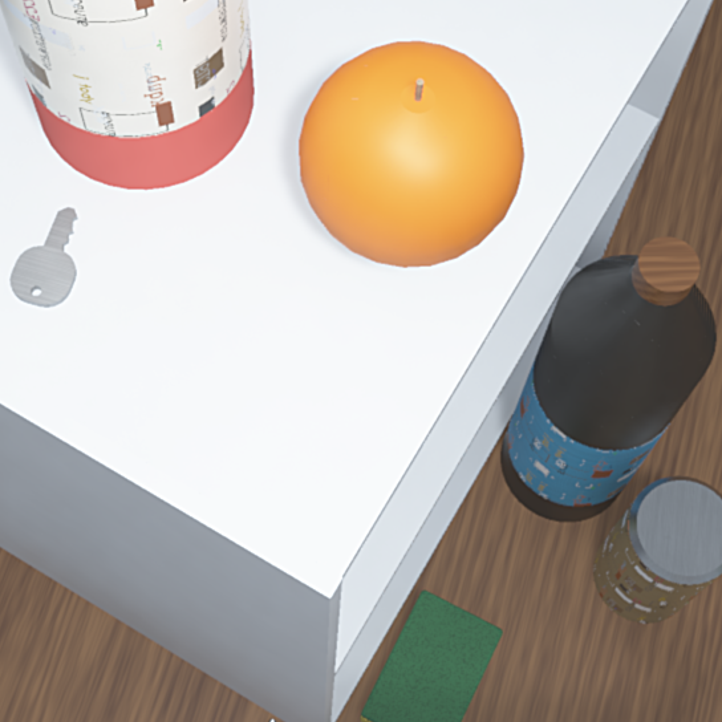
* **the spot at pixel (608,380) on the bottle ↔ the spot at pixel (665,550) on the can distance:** 14 centimeters
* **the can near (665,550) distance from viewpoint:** 82 centimeters
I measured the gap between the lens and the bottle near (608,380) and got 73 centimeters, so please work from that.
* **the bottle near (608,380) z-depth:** 73 centimeters
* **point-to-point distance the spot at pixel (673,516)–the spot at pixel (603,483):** 6 centimeters
